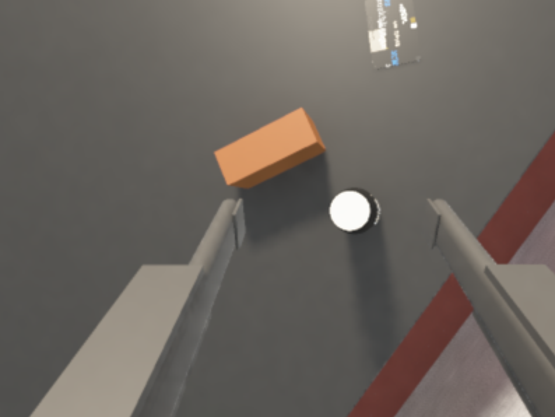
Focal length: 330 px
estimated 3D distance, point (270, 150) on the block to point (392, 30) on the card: 20.3 cm
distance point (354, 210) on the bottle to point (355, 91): 19.5 cm
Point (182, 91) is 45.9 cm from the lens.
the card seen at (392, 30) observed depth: 37.1 cm
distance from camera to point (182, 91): 45.9 cm
